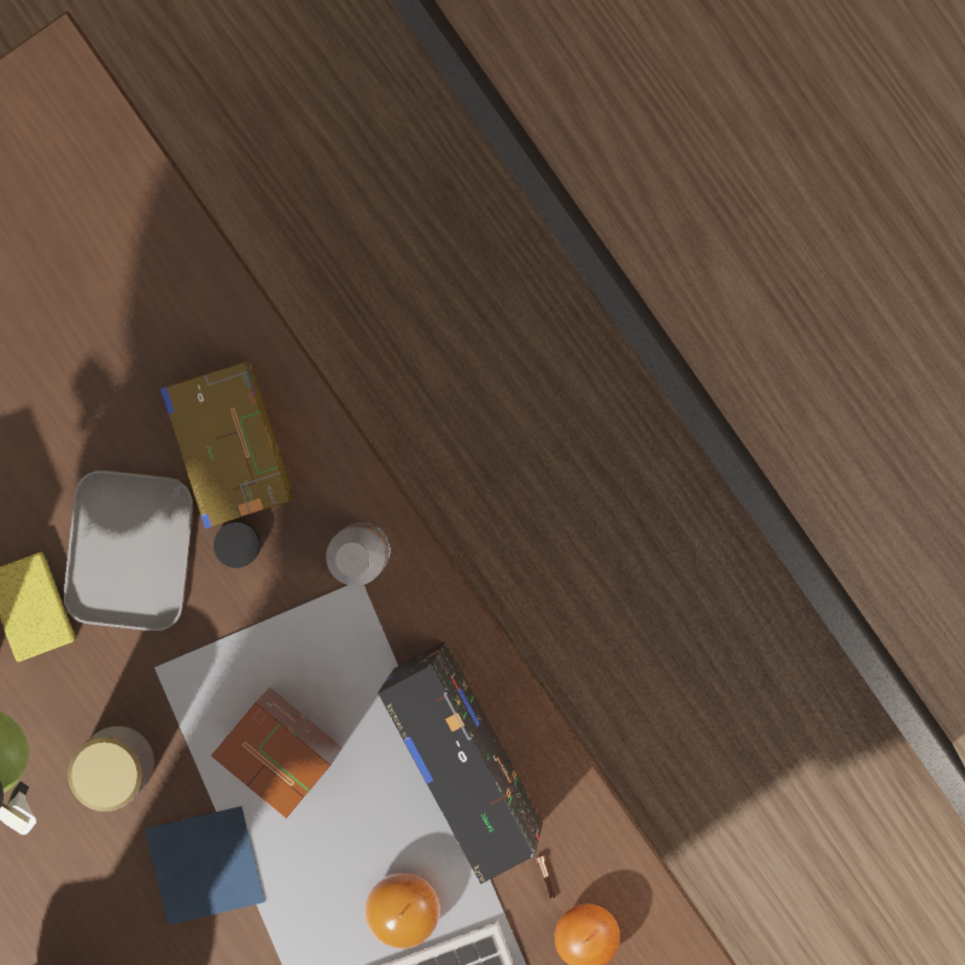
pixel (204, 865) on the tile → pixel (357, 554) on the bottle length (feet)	1.2
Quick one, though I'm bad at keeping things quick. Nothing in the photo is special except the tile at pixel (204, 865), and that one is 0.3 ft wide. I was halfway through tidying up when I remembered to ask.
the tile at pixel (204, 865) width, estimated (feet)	0.3
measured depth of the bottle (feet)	15.9
